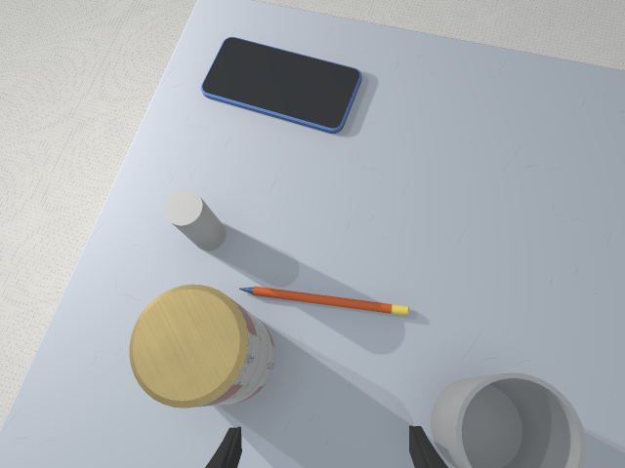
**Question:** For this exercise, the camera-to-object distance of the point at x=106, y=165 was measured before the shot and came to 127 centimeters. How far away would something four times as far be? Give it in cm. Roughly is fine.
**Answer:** 508 centimeters

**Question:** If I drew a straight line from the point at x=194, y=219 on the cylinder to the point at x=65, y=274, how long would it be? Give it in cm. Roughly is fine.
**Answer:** approx. 94 centimeters

